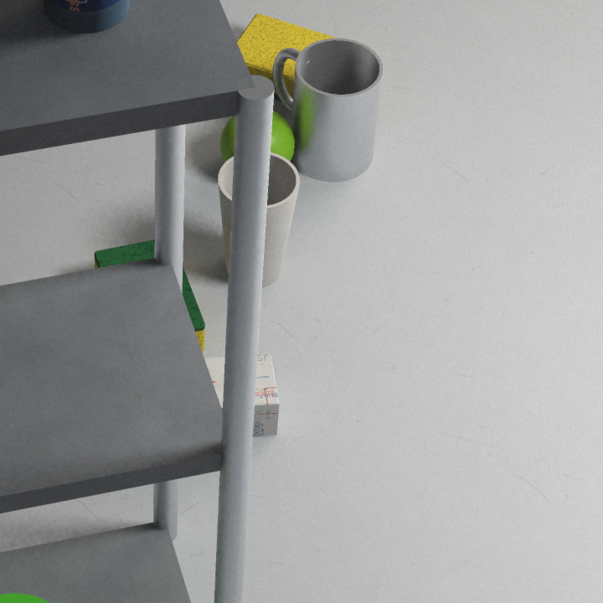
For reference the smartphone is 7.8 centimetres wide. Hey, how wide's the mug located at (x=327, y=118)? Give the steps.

Distance ≈ 184.5 cm
Edges: (290, 110), (378, 110)
Apparent size = 378 - 290 = 88 px
Focal length ≈ 2080 px
Actual size = distance · apparent size / focal length = 184.5 · 88 / 2080 = 7.8 cm
